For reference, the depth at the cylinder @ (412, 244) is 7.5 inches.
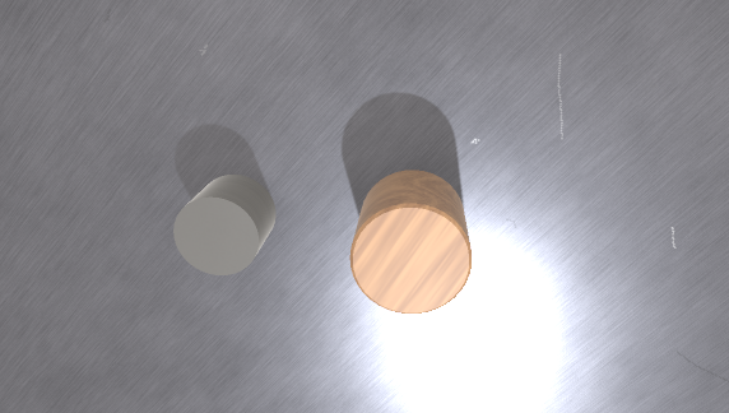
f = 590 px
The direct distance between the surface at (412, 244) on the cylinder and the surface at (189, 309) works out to 4.4 inches.
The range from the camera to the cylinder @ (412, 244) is 7.5 inches.
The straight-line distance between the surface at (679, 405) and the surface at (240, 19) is 9.4 inches.
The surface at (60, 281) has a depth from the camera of 9.9 inches.
